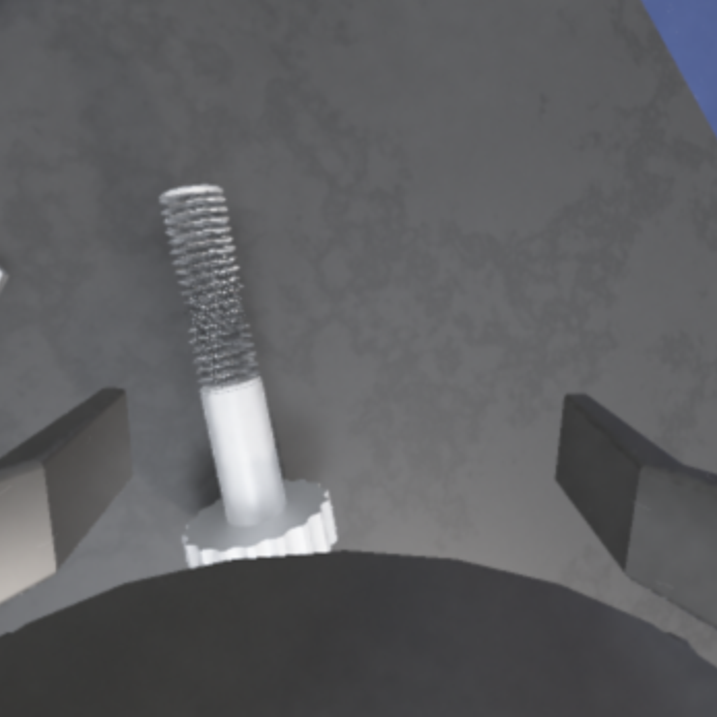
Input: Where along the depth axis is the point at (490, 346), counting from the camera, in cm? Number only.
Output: 22.5
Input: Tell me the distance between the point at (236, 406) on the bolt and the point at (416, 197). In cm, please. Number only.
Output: 11.4
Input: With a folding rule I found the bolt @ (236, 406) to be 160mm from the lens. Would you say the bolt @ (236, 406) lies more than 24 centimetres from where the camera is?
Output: no
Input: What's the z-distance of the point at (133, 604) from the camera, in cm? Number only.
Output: 2.4
